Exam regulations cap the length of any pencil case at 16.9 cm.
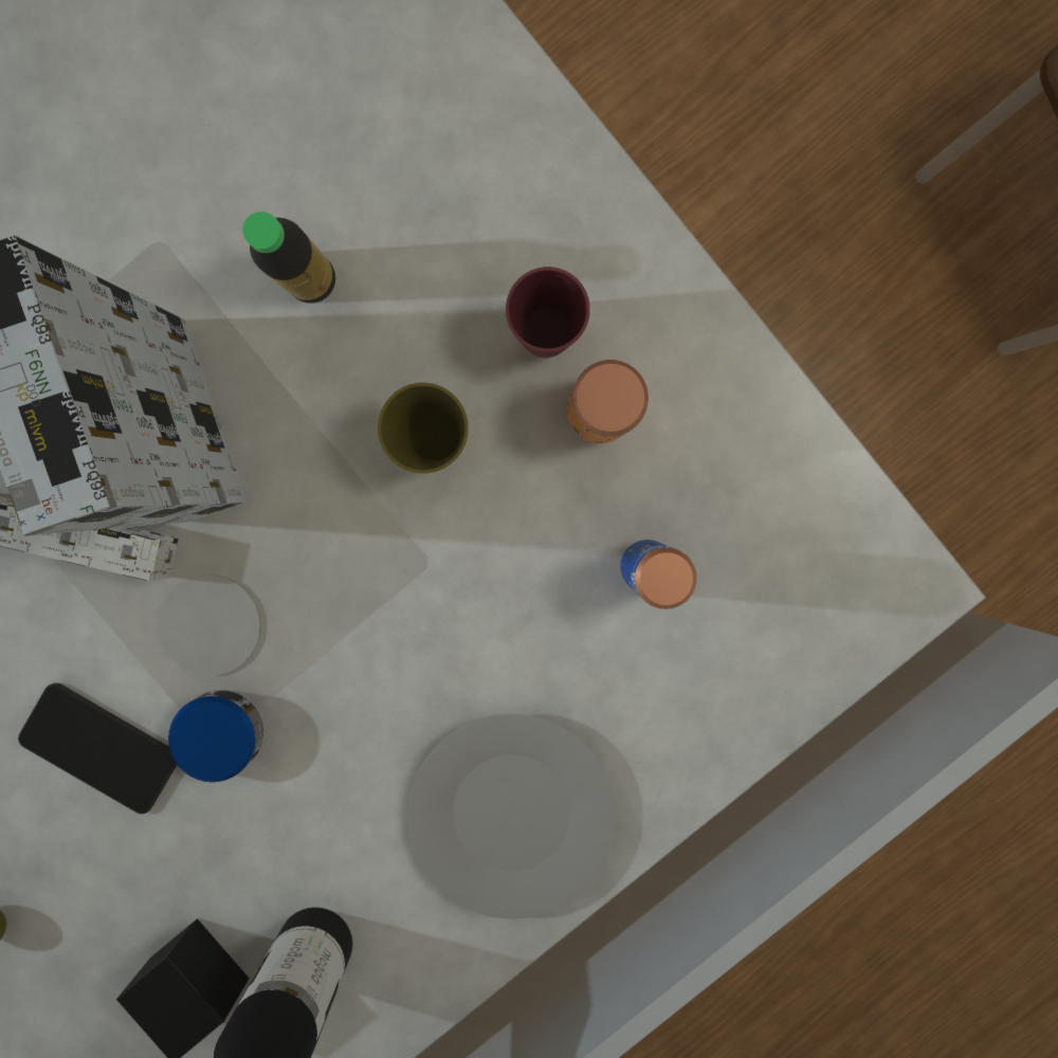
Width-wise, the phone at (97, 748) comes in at 7.3 cm.
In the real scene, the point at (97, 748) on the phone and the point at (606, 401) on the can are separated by 61.2 cm, point to point.
